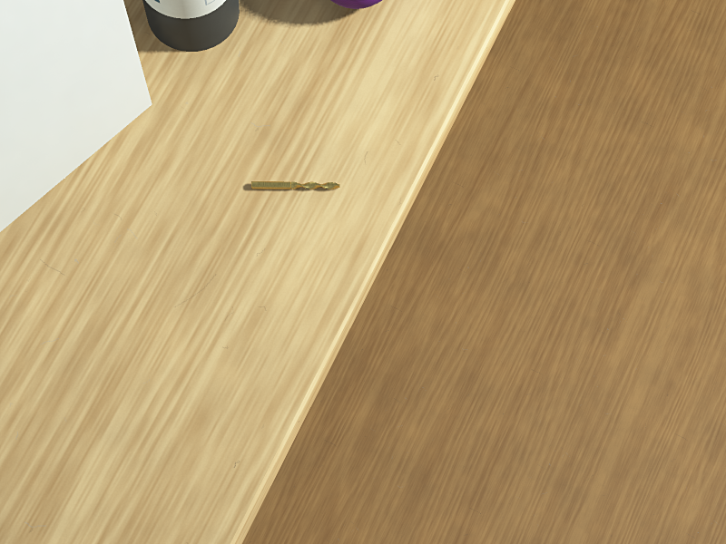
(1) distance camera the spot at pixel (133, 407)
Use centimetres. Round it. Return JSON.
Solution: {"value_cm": 77}
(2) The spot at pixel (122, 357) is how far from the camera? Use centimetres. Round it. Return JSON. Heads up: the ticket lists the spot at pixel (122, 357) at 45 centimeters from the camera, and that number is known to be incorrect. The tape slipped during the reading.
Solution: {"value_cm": 78}
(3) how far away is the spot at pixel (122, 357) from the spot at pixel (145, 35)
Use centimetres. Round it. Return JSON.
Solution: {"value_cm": 22}
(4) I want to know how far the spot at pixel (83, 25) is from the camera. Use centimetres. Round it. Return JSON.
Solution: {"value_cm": 71}
